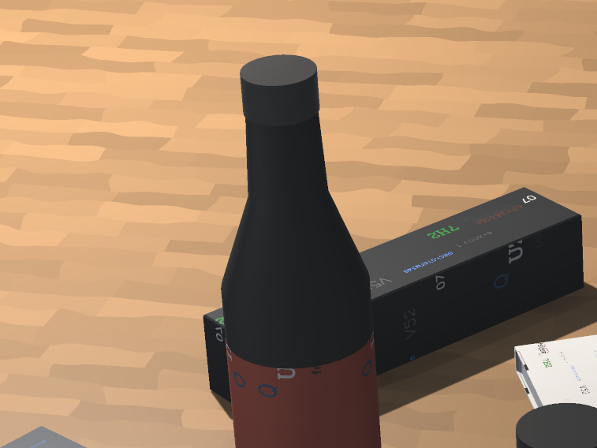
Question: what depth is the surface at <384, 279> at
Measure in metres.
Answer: 1.43

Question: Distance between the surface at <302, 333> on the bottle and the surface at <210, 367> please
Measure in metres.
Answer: 0.23

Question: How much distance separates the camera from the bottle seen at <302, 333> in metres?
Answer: 1.2

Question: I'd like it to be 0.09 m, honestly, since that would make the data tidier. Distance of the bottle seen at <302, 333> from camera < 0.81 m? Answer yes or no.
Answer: no

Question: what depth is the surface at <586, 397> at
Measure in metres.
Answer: 1.37

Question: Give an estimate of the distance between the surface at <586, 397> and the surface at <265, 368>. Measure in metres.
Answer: 0.22

